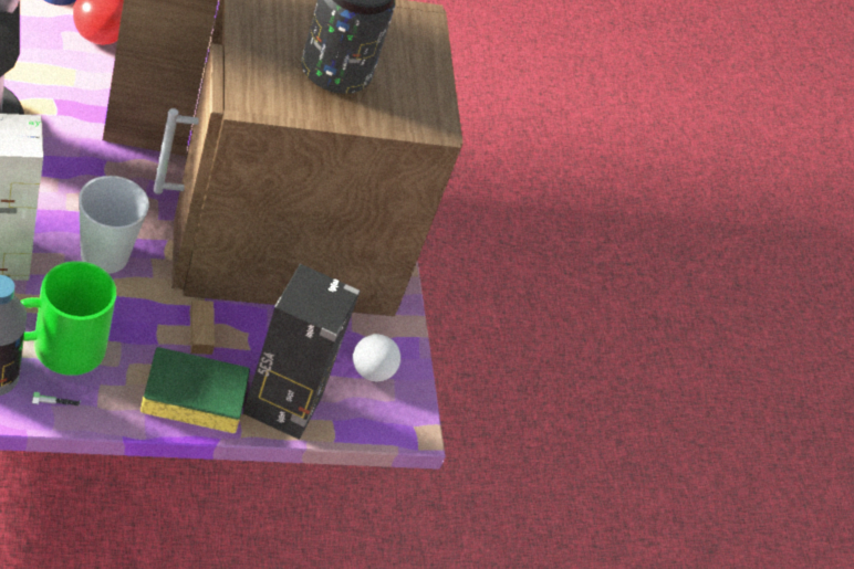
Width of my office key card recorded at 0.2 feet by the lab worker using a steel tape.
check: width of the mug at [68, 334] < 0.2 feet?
nope
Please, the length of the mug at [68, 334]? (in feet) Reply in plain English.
Along its longest axis, the mug at [68, 334] measures 0.4 feet.
